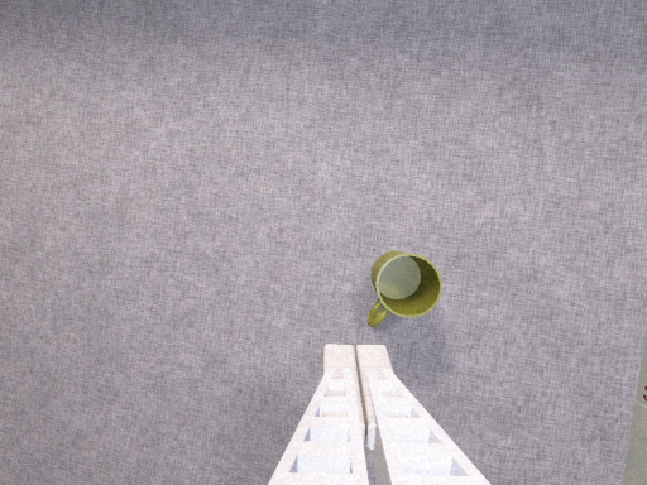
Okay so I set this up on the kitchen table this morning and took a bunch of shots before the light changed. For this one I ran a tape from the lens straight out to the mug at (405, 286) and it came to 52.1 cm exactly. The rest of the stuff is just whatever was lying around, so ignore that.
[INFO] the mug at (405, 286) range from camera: 52.1 cm.
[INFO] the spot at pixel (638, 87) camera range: 48.1 cm.
